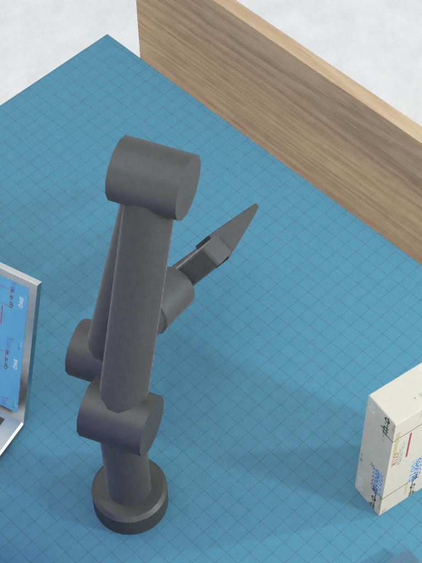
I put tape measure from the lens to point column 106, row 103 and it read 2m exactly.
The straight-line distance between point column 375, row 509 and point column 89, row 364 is 0.4m.
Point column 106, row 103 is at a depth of 2m.
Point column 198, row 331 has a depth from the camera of 1.8m.
